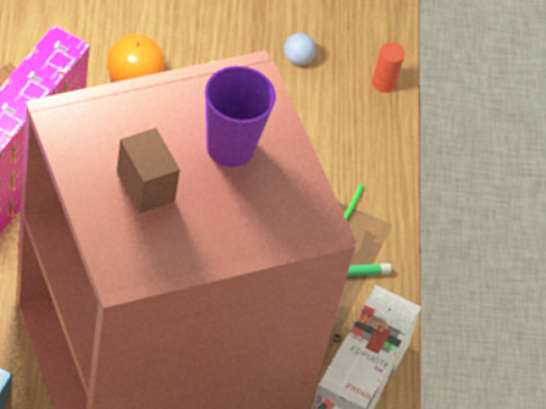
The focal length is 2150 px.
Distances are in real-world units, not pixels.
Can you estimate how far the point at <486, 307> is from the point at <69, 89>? 1.11 meters
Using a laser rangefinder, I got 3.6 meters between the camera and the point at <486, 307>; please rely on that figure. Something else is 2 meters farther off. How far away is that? 5.6 meters
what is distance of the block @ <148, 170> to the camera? 2.25 meters
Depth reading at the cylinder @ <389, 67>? 2.91 meters
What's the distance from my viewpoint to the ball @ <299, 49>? 2.93 meters
